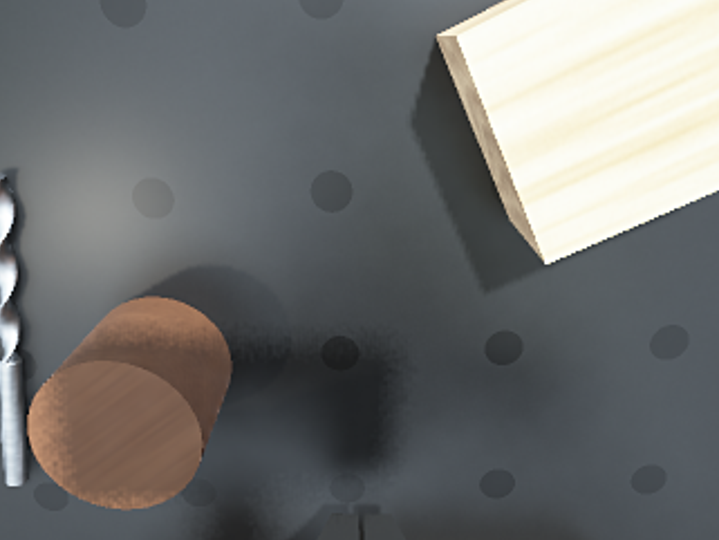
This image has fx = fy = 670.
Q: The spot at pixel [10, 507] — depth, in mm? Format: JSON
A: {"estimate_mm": 158}
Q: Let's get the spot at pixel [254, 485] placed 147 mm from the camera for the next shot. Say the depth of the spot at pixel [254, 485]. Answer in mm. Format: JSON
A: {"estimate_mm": 155}
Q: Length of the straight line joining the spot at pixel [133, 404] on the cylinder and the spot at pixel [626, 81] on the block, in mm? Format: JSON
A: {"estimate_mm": 94}
